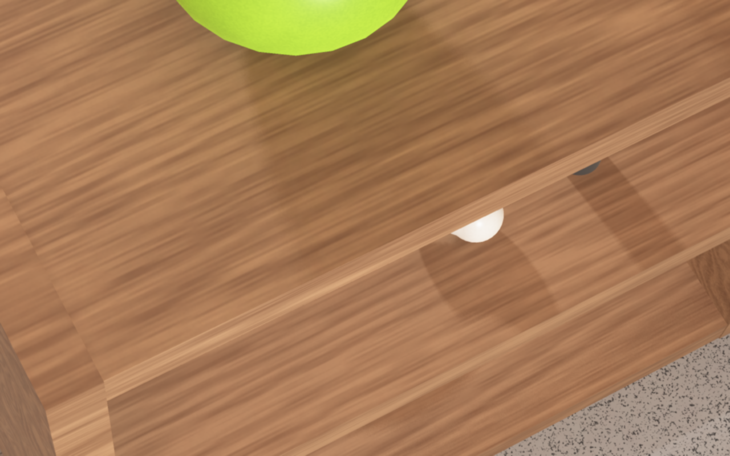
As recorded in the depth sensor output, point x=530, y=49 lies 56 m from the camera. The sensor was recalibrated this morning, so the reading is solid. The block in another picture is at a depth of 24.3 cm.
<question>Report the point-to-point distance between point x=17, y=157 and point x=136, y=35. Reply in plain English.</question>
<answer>Around 4.9 cm, point to point.</answer>
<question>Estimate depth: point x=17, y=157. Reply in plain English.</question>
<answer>Estimated at 53.5 cm.</answer>
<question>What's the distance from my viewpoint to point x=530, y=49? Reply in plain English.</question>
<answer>I think there's been a mix-up: it looks like 55.9 cm, not 56 m.</answer>
